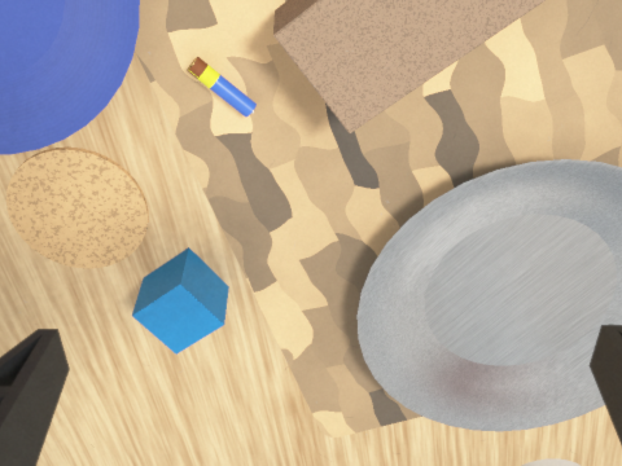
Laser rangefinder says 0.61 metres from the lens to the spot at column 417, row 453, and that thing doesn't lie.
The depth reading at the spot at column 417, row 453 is 0.61 metres.
